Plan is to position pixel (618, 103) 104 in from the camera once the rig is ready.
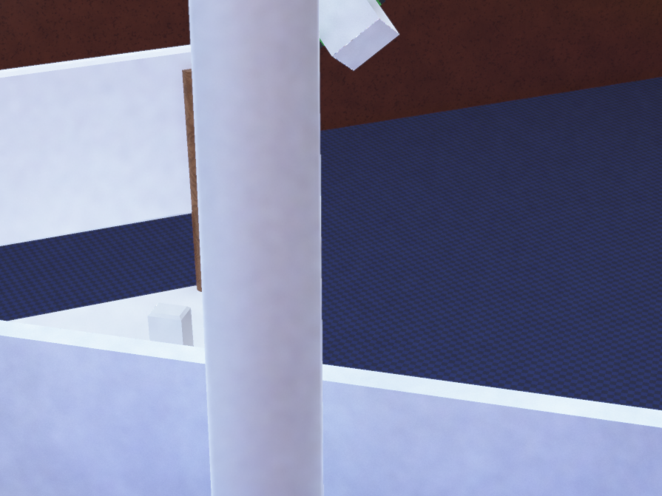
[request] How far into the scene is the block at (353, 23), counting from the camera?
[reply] 41.8 in
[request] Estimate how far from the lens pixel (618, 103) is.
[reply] 162.7 in
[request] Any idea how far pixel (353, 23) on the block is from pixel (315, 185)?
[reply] 15.3 in
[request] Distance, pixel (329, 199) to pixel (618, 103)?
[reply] 42.6 in
